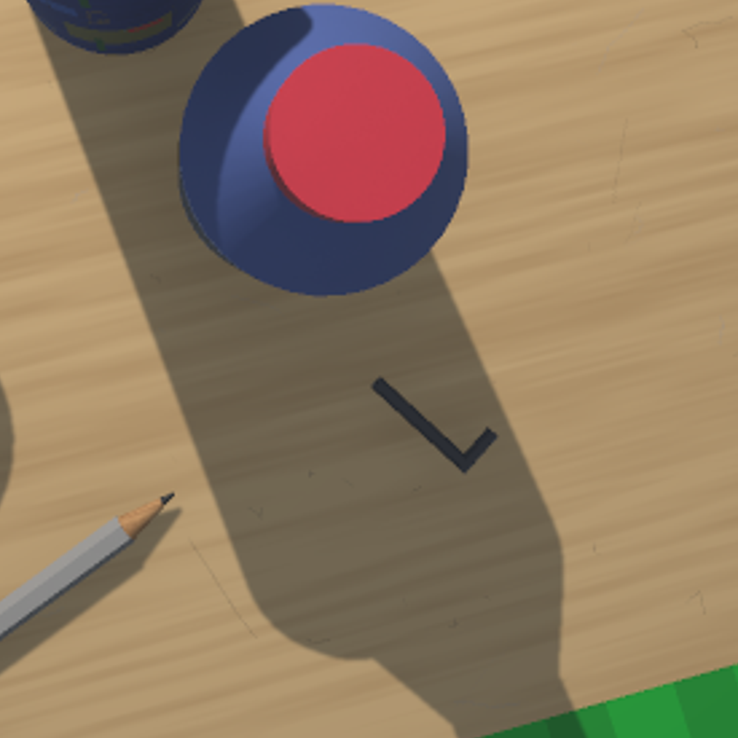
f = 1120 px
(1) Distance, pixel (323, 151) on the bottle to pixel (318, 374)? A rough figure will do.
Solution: 0.14 m
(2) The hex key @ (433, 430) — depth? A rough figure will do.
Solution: 0.33 m
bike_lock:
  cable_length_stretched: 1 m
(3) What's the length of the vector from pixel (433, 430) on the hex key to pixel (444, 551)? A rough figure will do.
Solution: 0.04 m
